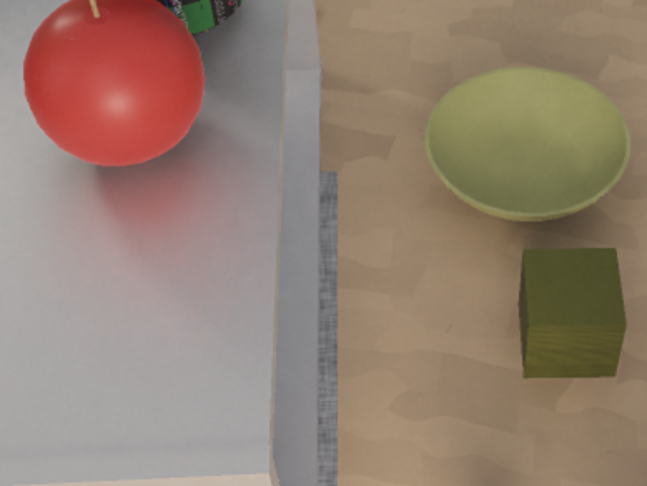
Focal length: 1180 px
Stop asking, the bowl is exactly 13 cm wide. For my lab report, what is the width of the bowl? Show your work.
True size ≈ 13.0 cm (your figure)
No estimate is needed, so the answer is 13.0 cm.
